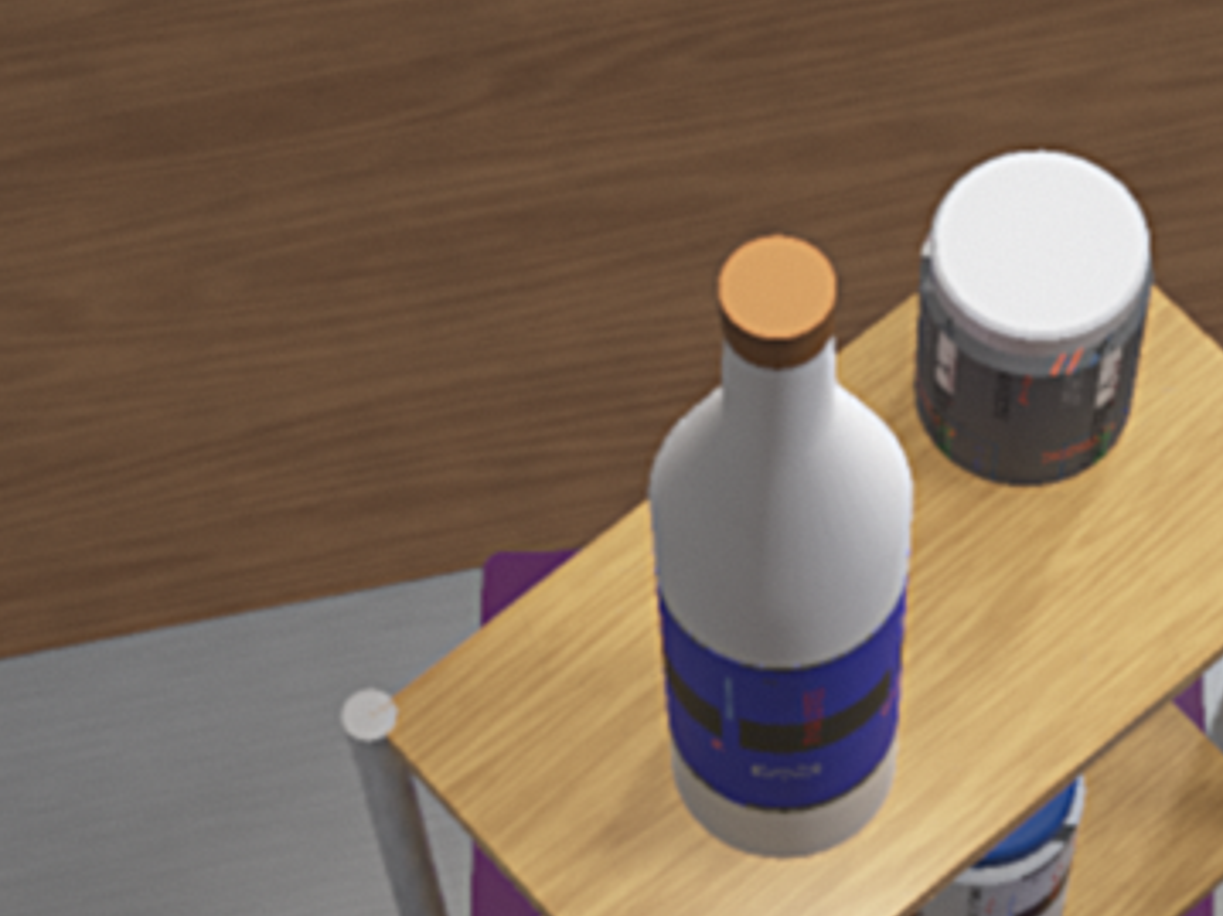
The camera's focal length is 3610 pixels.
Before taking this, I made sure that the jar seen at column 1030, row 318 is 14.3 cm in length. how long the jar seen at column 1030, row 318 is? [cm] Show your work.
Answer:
Actual size ≈ 14.3 cm (your figure)
Answer: 14.3 cm
